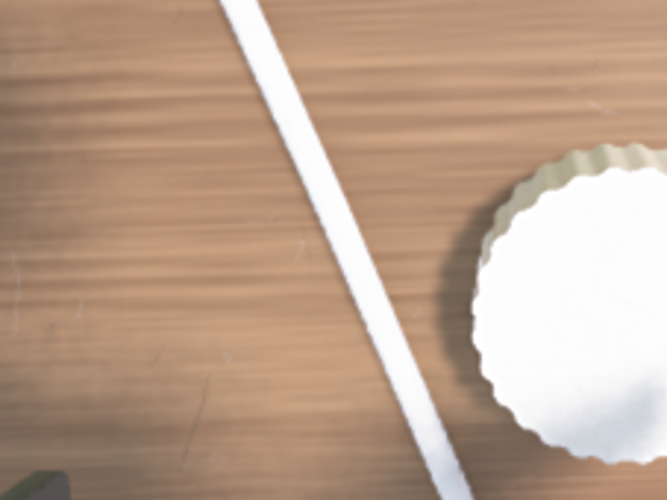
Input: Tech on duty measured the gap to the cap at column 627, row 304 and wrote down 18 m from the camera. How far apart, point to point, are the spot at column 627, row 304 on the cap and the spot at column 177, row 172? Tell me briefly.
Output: Around 8.1cm.
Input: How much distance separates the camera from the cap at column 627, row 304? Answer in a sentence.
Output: About 17.8cm, going by the photo. Is 18 m a typo?
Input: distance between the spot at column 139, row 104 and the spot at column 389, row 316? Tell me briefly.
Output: About 5.6cm, straight-line.
